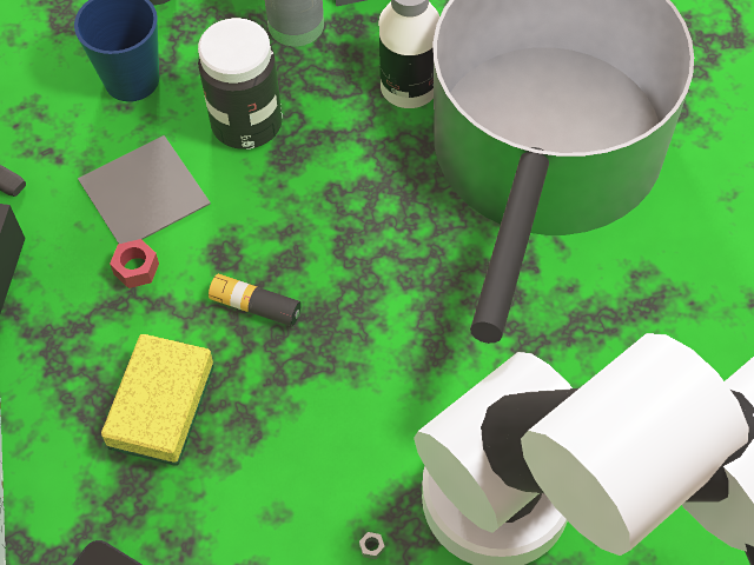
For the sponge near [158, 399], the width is 59 mm.
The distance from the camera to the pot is 1153 mm.
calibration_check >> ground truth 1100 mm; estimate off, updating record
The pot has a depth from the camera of 1100 mm.
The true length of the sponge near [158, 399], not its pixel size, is 85 mm.
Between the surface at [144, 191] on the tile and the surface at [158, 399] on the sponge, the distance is 195 mm.
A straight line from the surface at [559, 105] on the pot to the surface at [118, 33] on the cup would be 364 mm long.
